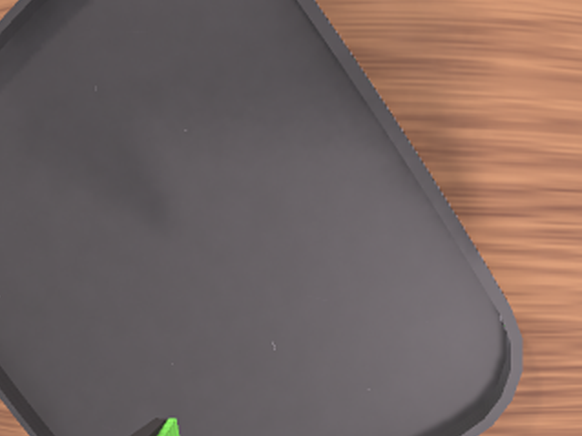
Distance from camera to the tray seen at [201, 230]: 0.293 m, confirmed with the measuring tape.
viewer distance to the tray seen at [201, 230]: 0.293 m
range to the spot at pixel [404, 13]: 0.256 m
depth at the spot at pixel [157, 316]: 0.309 m
